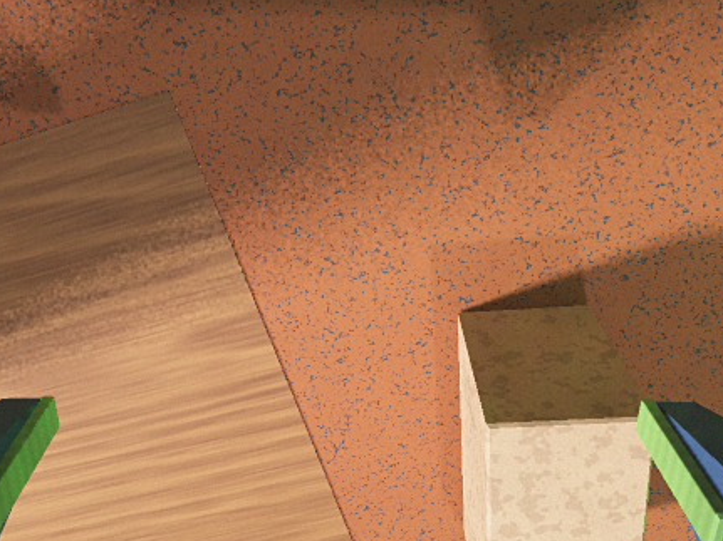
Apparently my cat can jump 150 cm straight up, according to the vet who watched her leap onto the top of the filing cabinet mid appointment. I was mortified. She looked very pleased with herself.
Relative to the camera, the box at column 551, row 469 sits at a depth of 16.6 cm.
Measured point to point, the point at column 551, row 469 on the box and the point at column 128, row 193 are 13.2 cm apart.
